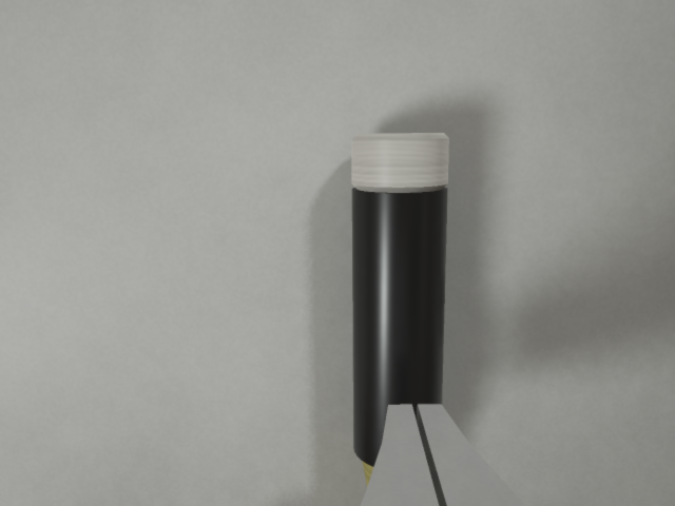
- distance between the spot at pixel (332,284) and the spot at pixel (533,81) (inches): 2
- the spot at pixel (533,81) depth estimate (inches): 4
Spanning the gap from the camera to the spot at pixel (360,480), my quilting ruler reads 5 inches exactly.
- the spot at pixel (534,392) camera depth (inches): 5
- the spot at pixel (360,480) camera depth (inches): 5
